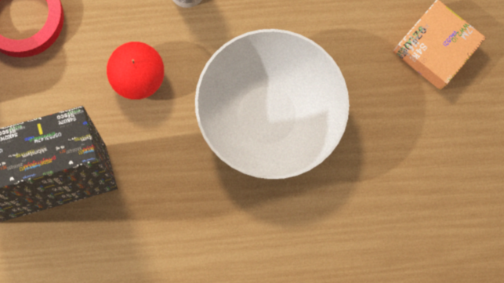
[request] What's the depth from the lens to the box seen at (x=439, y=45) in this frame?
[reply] 93.9 cm
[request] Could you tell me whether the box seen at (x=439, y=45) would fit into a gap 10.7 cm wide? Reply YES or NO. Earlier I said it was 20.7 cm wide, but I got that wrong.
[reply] YES
